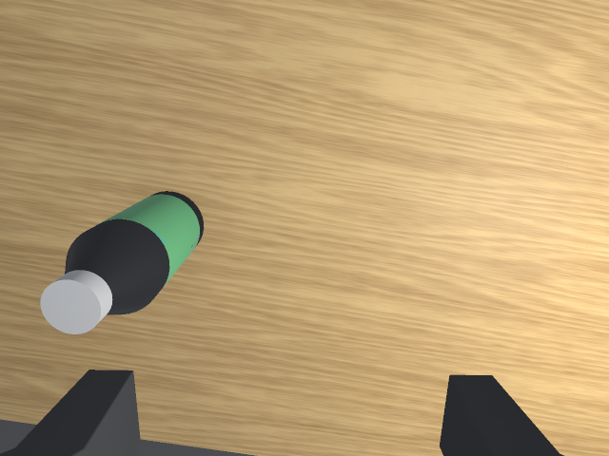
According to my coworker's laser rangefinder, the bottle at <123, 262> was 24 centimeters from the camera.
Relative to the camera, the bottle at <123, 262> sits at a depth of 24 centimeters.
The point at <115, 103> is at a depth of 34.4 centimeters.
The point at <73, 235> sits 37.5 centimeters from the camera.
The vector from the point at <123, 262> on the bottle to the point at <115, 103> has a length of 16.9 centimeters.
